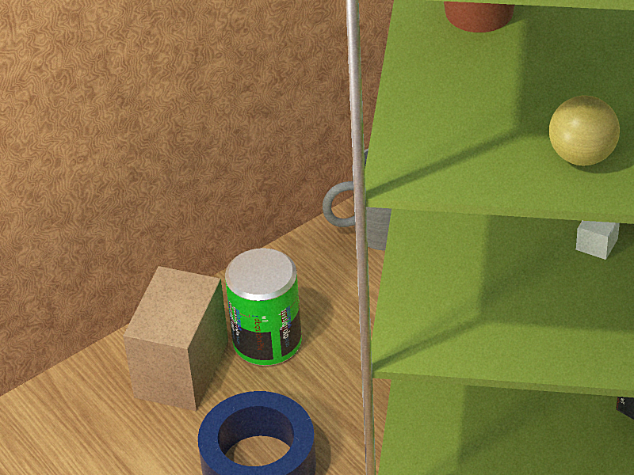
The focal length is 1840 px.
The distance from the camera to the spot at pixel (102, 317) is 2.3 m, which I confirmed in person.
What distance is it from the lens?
2.3 m
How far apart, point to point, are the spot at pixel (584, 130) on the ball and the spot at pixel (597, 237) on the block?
0.27 m
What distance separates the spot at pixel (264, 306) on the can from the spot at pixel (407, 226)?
0.2 m
